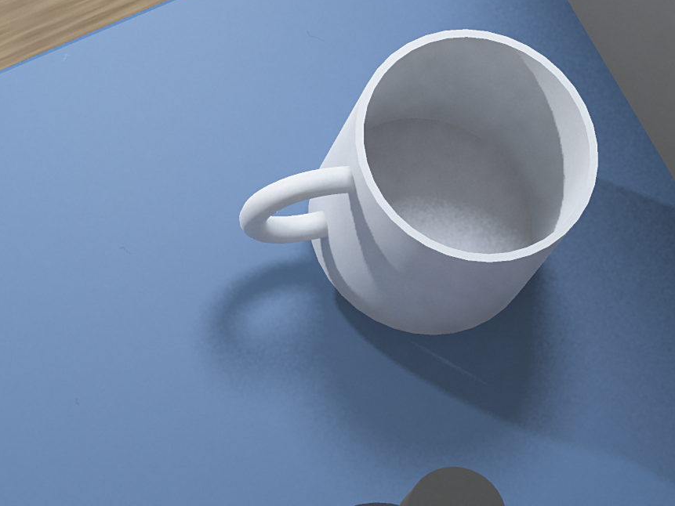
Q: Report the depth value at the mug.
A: 117 centimetres from the camera.
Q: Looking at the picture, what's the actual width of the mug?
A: Approximately 11.9 centimetres.
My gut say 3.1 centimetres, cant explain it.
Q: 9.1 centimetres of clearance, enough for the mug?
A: No
